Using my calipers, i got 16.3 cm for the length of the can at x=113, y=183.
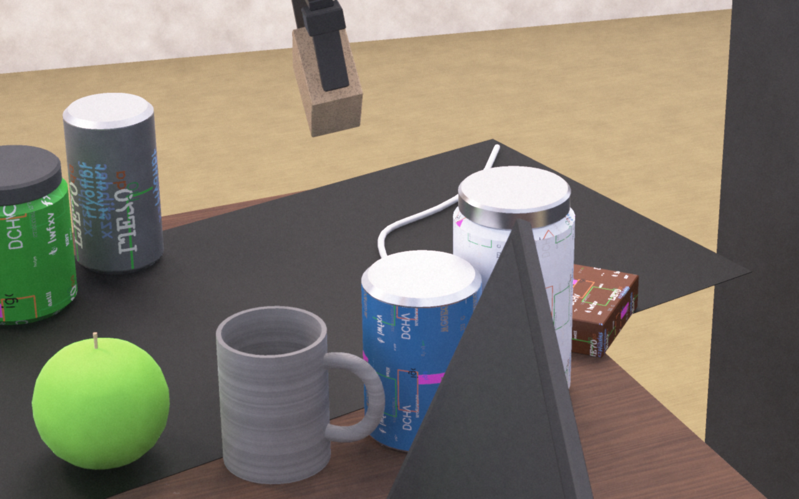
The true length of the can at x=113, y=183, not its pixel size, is 16.3 cm.
